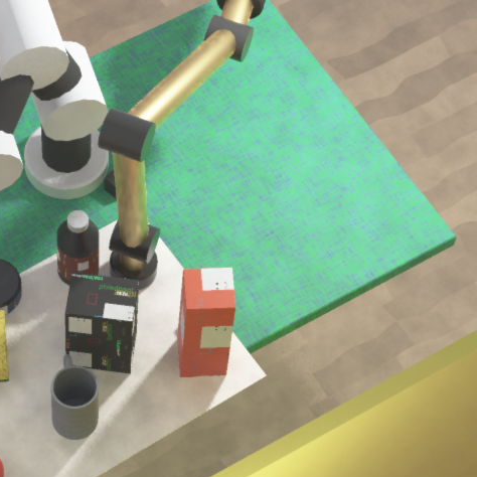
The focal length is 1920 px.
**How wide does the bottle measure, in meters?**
0.06 m

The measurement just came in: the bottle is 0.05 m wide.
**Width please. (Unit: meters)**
0.05 m

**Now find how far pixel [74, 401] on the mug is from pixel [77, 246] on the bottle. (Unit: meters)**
0.19 m

